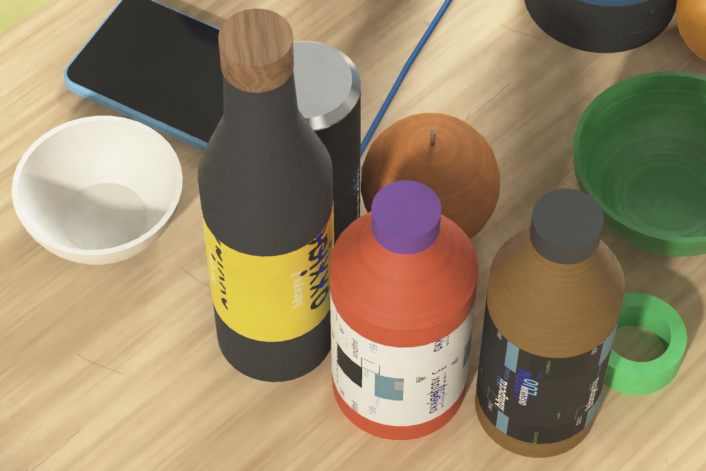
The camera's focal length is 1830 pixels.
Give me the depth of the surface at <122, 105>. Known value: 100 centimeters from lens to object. You said it's 100 centimeters.
